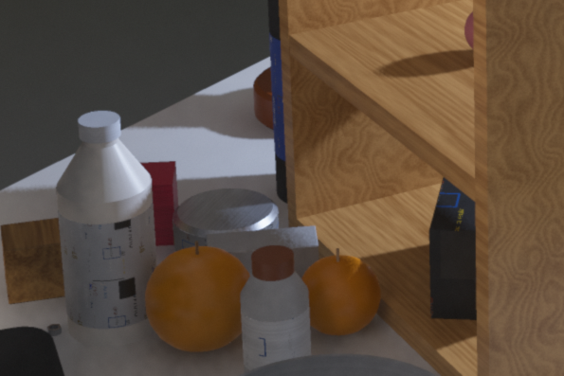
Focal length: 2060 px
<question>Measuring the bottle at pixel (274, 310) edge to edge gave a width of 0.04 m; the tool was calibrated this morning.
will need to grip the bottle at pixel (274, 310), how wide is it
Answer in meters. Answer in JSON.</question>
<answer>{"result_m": 0.04}</answer>
